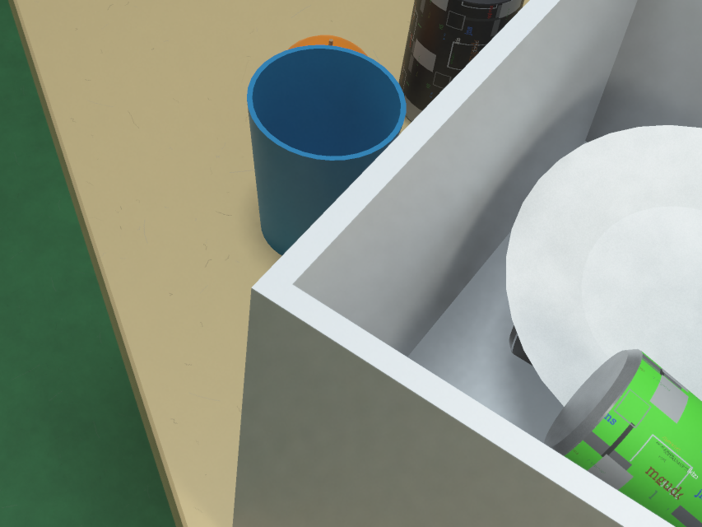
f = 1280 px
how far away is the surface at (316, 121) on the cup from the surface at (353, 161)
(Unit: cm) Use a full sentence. The straight-line distance between the surface at (316, 121) on the cup and the surface at (353, 161) is 9.2cm.
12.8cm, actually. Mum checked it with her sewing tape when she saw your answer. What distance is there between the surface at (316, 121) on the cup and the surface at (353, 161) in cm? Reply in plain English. Straight-line distance, the surface at (316, 121) on the cup to the surface at (353, 161): 12.8cm.
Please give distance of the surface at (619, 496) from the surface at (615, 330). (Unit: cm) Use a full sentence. Taking depth into account, the surface at (619, 496) and the surface at (615, 330) are 31.6cm apart.
